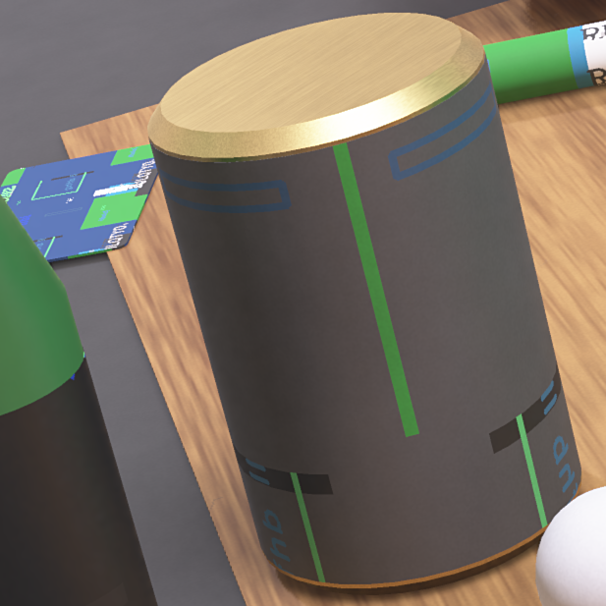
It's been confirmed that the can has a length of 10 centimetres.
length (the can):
10 centimetres.
